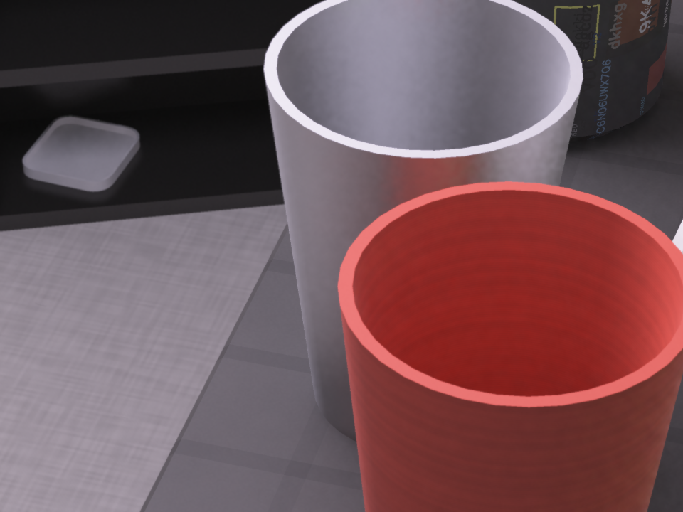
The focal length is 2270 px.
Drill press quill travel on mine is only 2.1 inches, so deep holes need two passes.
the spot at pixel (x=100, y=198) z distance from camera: 83.8 inches
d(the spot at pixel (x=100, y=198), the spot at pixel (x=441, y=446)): 66.7 inches
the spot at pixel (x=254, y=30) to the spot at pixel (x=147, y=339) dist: 11.9 inches
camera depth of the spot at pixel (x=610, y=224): 19.4 inches
